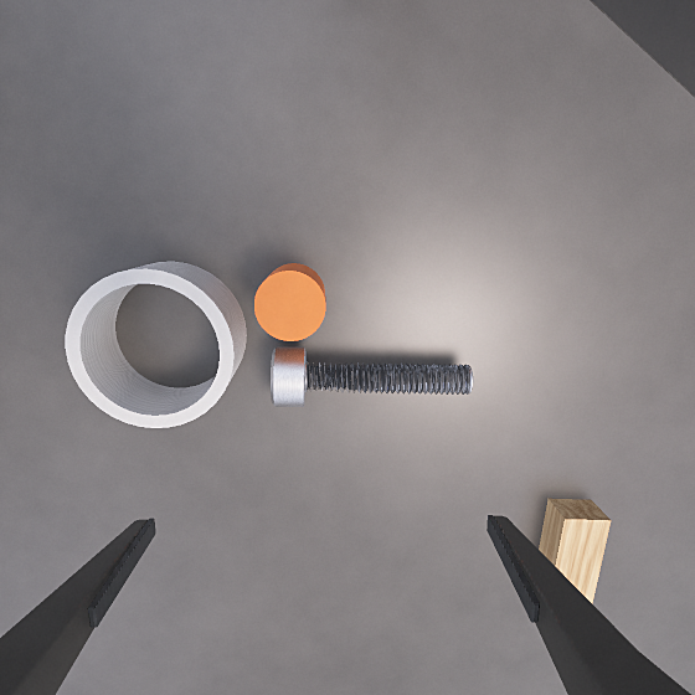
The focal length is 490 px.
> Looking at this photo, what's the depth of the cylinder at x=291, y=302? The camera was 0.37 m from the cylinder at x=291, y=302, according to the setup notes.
It's 0.37 m away.
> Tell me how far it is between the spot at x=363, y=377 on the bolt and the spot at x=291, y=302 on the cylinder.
I get 0.095 m.
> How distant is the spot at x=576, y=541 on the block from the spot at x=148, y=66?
I get 0.554 m.
